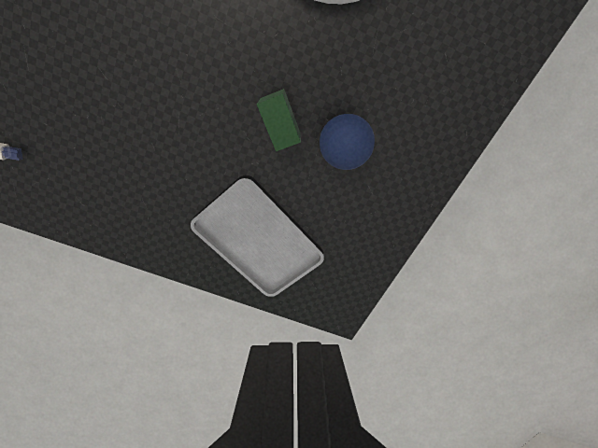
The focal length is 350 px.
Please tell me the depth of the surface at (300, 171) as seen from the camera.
I'd estimate 0.409 m.
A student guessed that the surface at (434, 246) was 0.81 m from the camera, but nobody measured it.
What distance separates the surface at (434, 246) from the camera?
It's 1.413 m away.
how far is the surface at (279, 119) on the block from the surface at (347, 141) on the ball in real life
The distance is about 0.068 m.
